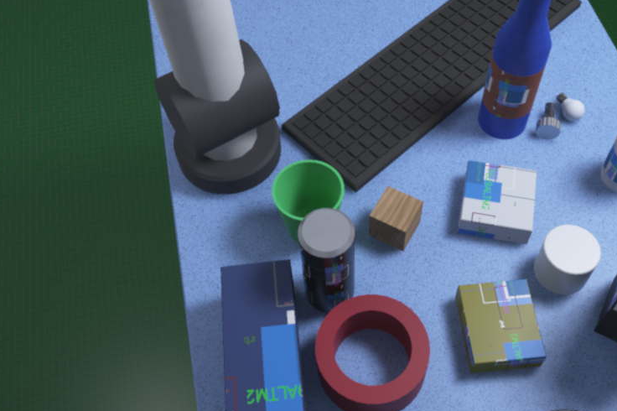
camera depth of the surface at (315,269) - 70 centimetres
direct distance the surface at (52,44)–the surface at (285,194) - 152 centimetres
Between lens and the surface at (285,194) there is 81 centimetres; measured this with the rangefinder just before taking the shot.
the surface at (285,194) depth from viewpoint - 81 centimetres
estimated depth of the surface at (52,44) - 208 centimetres
